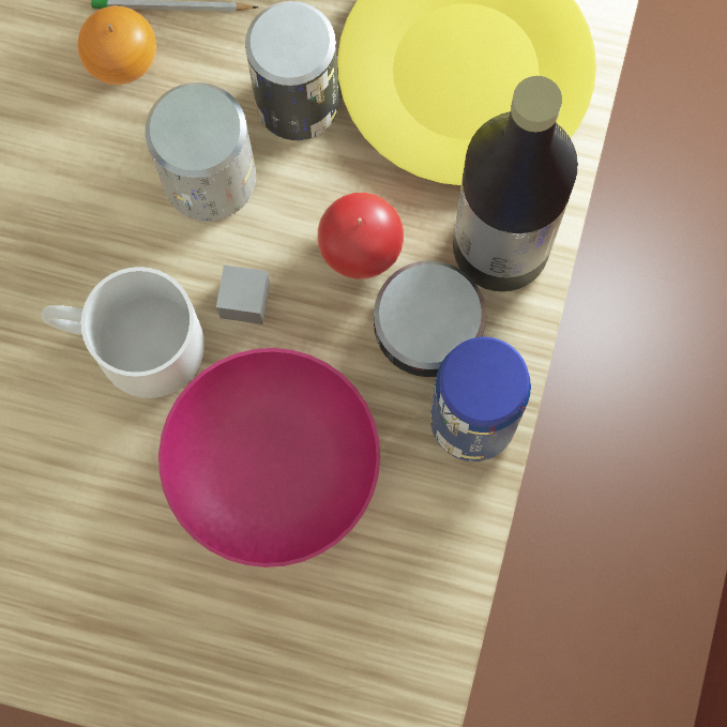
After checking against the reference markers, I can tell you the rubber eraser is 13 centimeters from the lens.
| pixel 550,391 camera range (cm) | 197 |
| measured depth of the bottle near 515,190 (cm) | 109 |
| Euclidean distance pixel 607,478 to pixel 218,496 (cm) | 79 |
